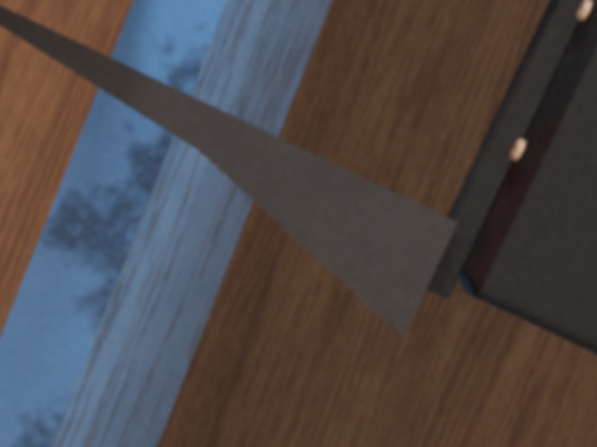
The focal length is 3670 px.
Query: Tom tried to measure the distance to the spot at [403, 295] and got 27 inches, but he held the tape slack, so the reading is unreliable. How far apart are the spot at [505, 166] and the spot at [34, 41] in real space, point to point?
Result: Just about 4.2 inches.
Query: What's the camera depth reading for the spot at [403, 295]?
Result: Approximately 31.8 inches.
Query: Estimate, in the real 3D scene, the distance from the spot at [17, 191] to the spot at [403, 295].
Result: approx 40.2 inches
